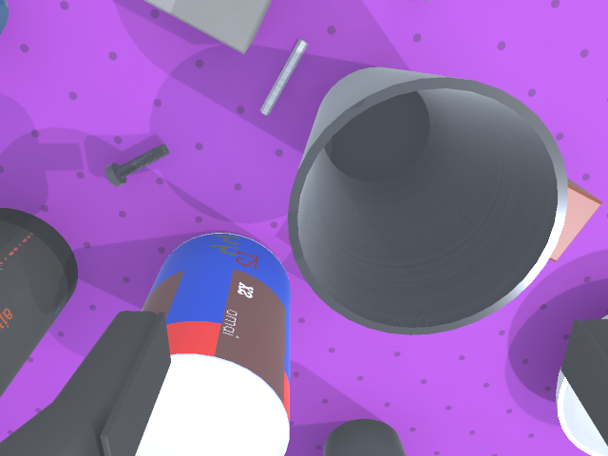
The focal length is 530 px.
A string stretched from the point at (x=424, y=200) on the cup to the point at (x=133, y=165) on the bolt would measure 14.1 cm.
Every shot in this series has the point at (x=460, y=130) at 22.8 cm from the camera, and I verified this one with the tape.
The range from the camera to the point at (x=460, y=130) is 22.8 cm.
